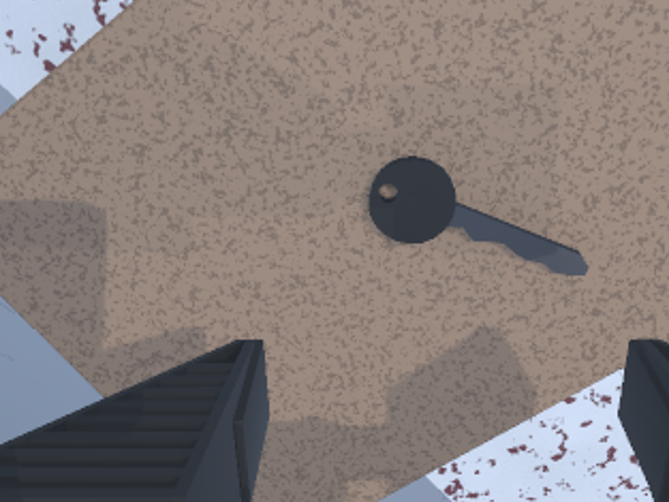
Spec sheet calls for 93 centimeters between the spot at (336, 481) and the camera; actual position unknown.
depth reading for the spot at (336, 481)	20 centimeters
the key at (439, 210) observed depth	17 centimeters
